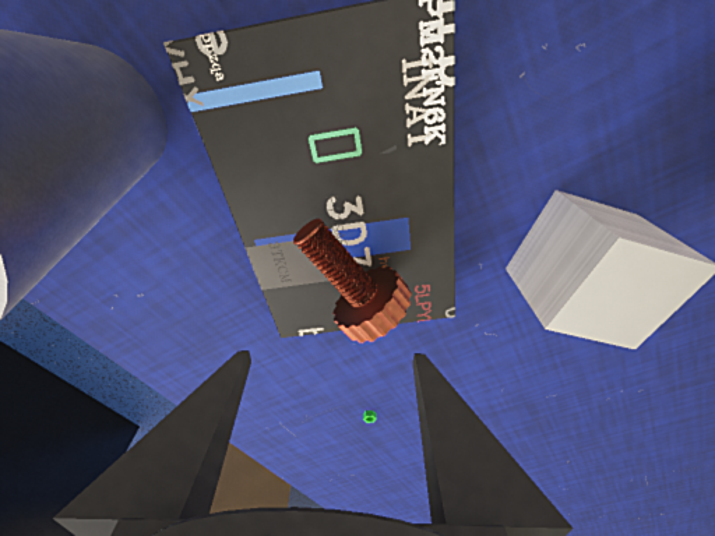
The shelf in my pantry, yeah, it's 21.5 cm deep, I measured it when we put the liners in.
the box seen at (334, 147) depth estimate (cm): 14.4
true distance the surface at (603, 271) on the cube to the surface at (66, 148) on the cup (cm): 19.5
